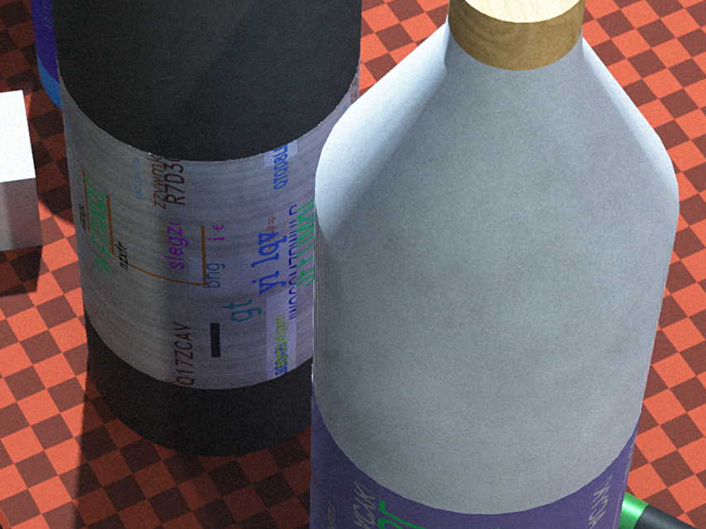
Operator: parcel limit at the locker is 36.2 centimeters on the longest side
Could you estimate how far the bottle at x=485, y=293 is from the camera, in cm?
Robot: 61.1
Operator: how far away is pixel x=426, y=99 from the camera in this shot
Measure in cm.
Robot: 60.2
